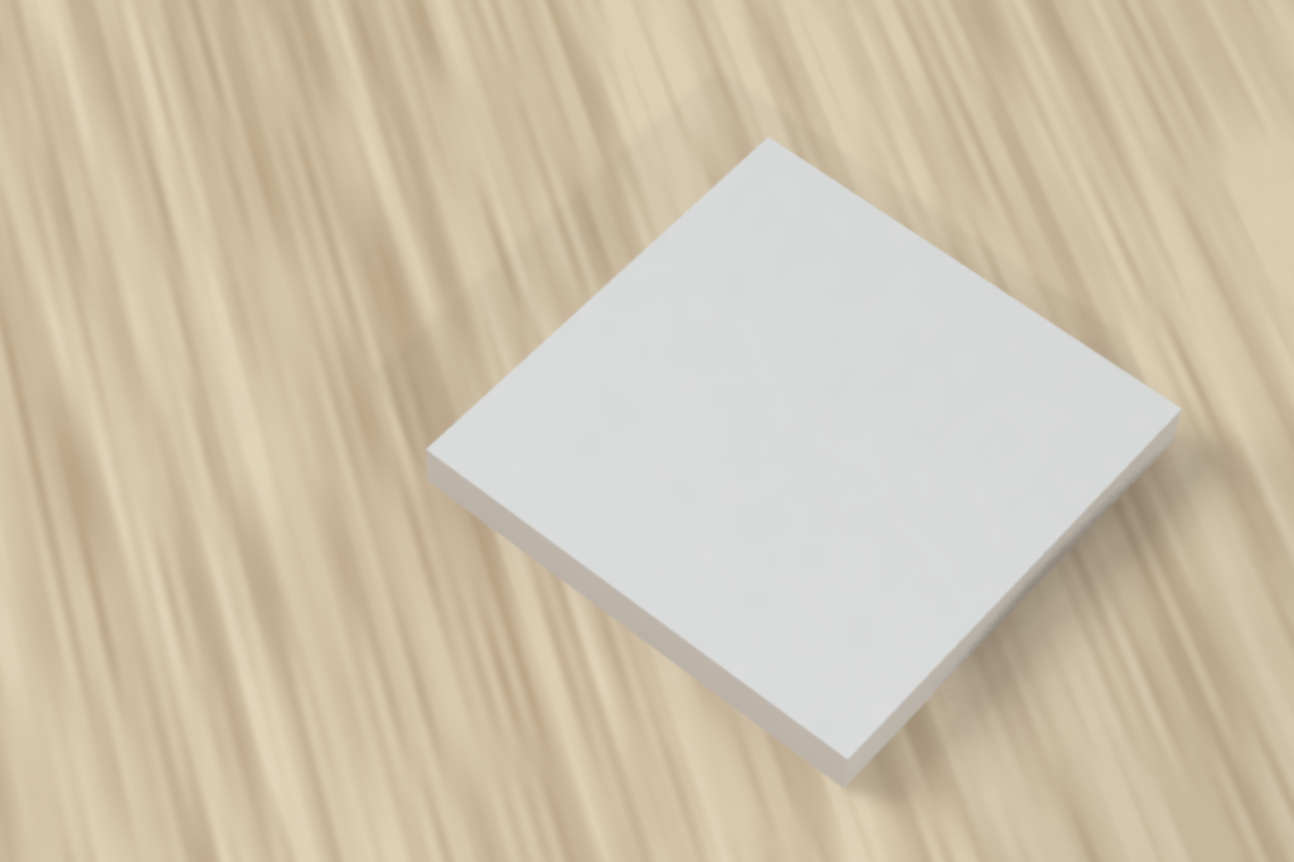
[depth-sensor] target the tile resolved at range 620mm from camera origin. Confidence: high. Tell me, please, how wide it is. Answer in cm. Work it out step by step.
Depth ≈ 62.0 cm, as given
Edges: (599, 292), (1019, 603)
Size in pixels = √((1019 − 599)² + (603 − 292)²) = 523 px
Focal length ≈ 3370 px
True size = depth × size in pixels ÷ focal length = 62.0 × 523 ÷ 3370 = 9.6 cm
